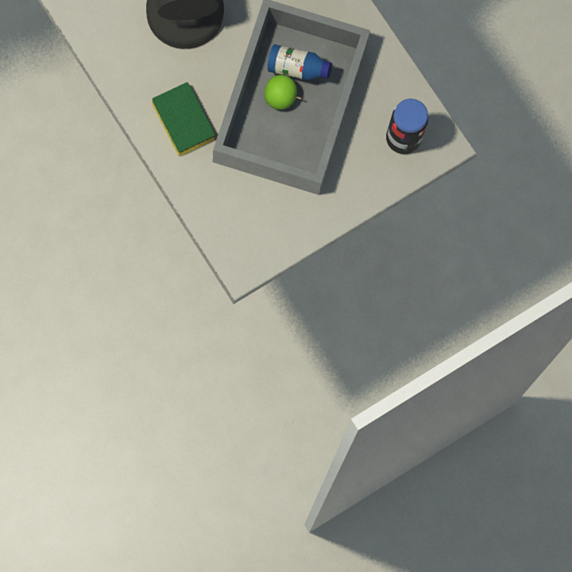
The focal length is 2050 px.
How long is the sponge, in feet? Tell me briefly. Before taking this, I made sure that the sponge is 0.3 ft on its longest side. 0.3 ft, going by the figure you gave.
